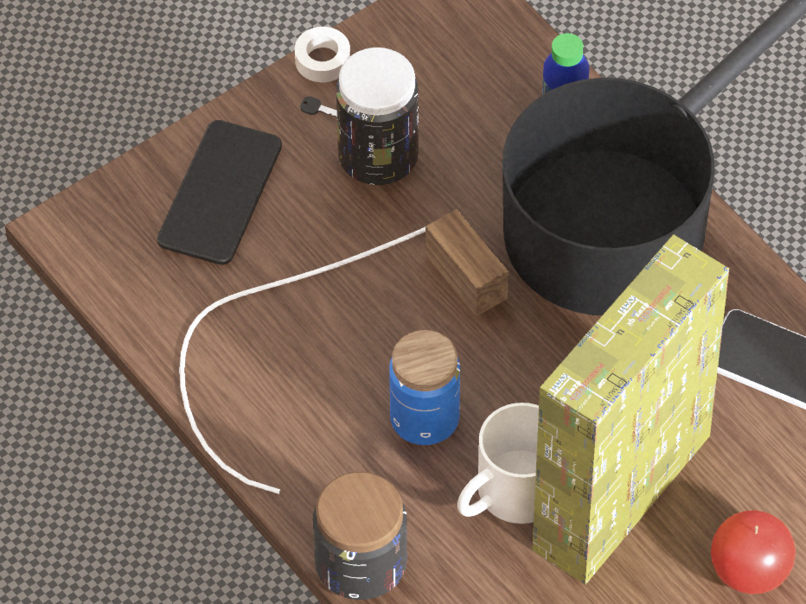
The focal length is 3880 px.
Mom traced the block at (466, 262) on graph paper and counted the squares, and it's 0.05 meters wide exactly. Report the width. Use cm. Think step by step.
Physical size ~ 5.0 cm (as stated)
There's nothing to calculate: the width is 5.0 cm.
